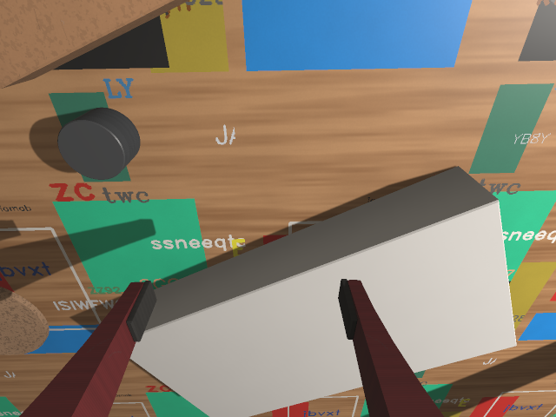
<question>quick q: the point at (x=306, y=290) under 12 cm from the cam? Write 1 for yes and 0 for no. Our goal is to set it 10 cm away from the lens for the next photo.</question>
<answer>0.</answer>
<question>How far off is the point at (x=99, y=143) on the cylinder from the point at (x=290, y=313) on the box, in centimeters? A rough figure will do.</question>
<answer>14 cm.</answer>
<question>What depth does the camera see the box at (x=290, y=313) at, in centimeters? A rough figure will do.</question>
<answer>18 cm.</answer>
